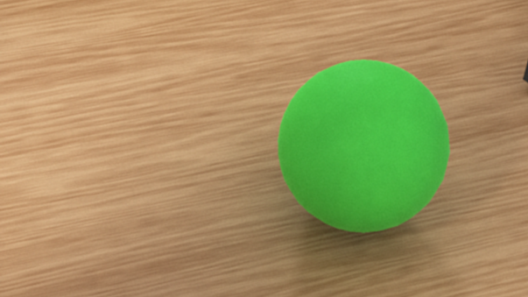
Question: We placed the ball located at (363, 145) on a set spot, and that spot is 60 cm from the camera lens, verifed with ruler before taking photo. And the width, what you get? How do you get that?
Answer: Depth = 60.0 cm, as given
Endpoints: (303, 206), (424, 85)
Apparent span = √((424 - 303)² + (206 - 85)²) = 171 px
Focal length ≈ 1940 px
Real span = depth · apparent span / focal length = 60.0 · 171 / 1940 = 5.3 cm
